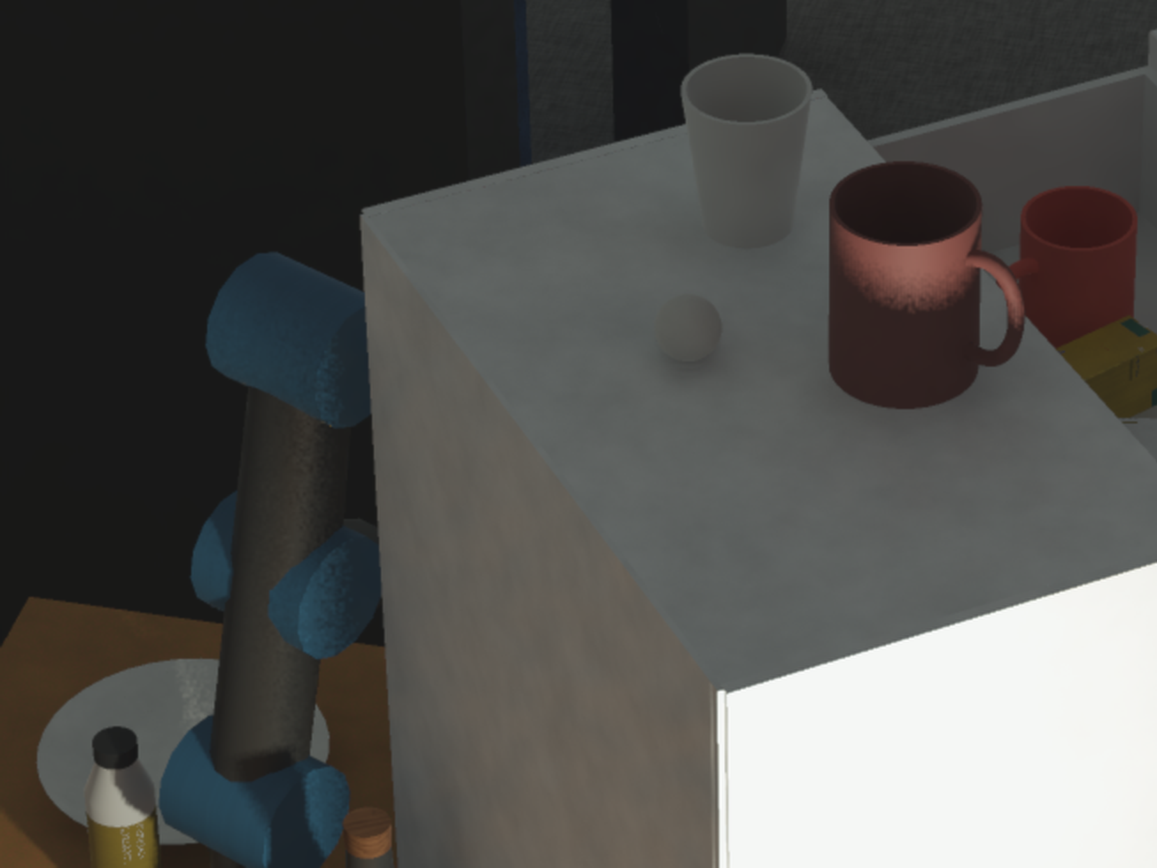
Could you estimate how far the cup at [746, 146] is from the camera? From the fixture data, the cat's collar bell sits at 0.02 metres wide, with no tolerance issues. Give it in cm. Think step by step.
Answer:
True span ≈ 6.7 cm
Edge pixels: (691, 151), (803, 151)
Span in the image = 803 - 691 = 112 px
Focal length ≈ 5450 px
Depth = focal length · true span / span in the image = 5450 · 6.7 / 112 = 326.0 cm
